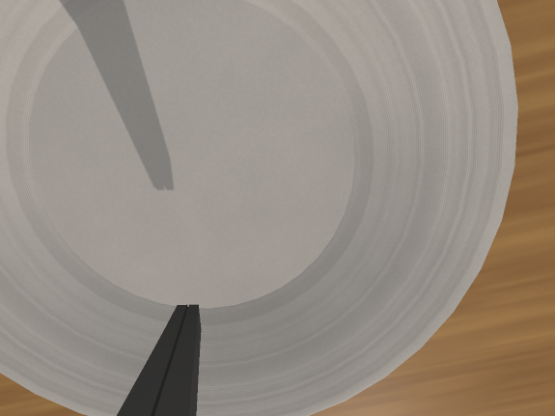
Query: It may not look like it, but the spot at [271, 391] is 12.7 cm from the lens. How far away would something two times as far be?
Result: 25.4 cm
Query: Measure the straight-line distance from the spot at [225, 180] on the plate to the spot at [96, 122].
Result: 3.9 cm
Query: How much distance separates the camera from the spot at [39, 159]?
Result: 11.4 cm
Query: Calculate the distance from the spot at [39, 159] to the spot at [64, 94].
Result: 2.1 cm
